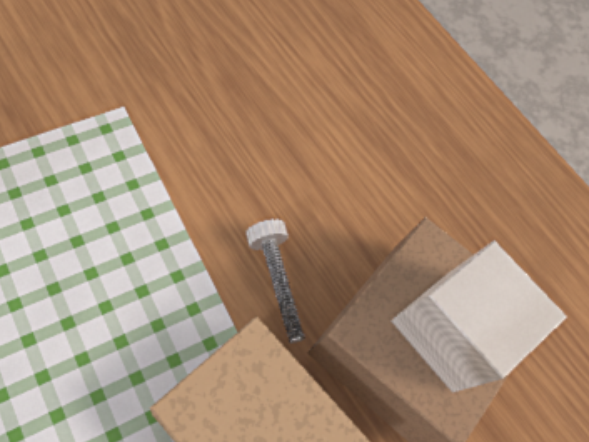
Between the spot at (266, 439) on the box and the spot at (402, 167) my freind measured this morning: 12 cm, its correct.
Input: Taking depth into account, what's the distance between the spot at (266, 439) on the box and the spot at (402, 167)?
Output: The stated value is 12 cm.
